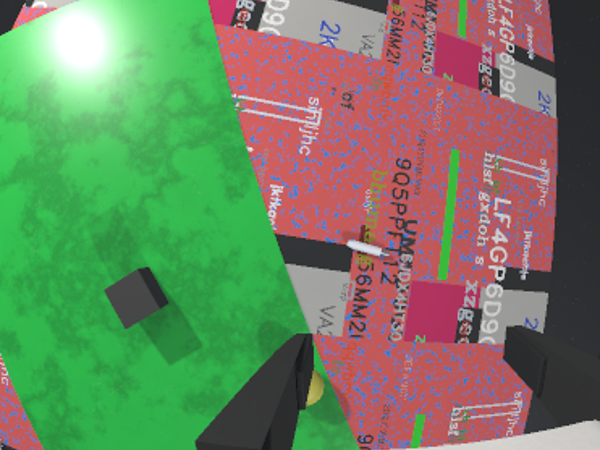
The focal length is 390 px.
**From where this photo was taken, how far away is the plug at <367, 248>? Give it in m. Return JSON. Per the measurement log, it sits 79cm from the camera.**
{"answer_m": 0.79}

